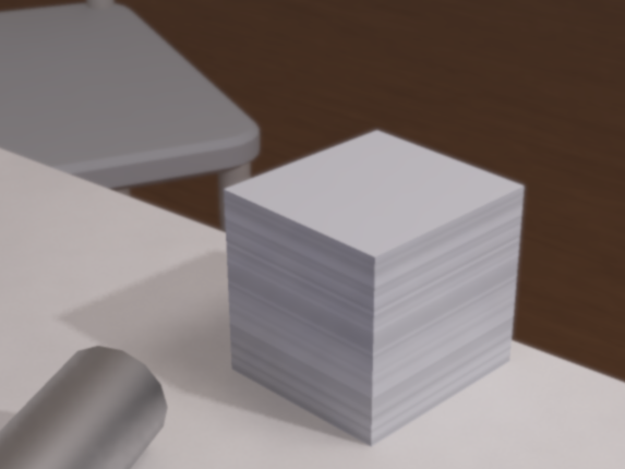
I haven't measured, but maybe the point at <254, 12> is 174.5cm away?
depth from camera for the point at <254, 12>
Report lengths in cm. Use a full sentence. Seen from the camera, the point at <254, 12> lies at a depth of 296.9cm.
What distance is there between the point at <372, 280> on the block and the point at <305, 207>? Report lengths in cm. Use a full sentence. From the point at <372, 280> on the block to the point at <305, 207> it is 2.9cm.
